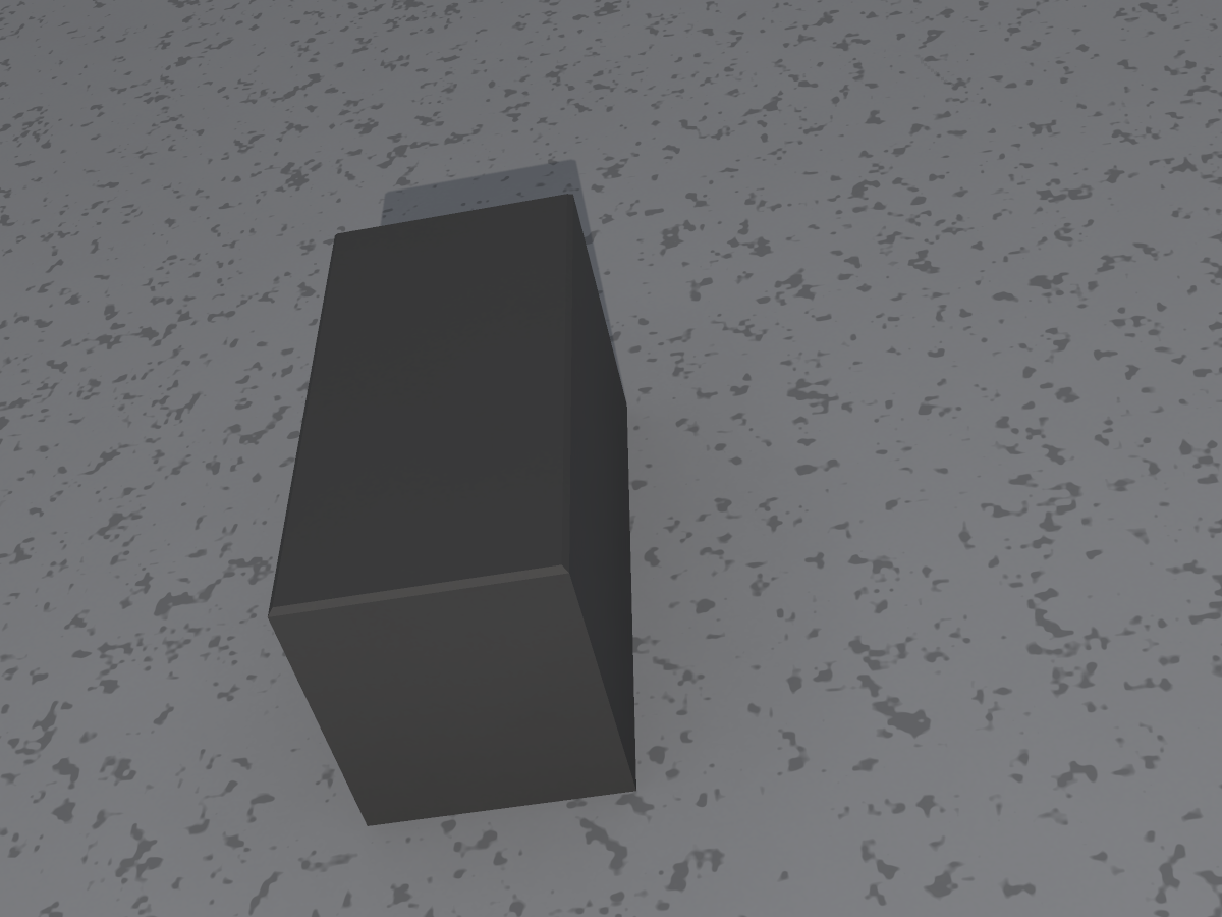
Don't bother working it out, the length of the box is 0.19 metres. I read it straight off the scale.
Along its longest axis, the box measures 0.19 metres.
